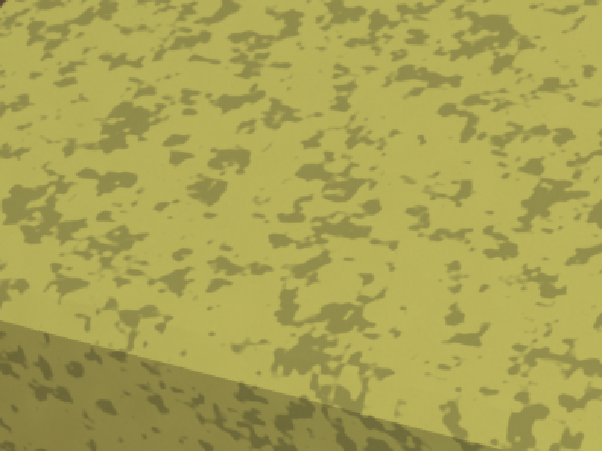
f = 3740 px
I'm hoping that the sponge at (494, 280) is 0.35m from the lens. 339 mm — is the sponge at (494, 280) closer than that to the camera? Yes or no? Yes
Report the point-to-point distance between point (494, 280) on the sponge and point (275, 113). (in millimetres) 30
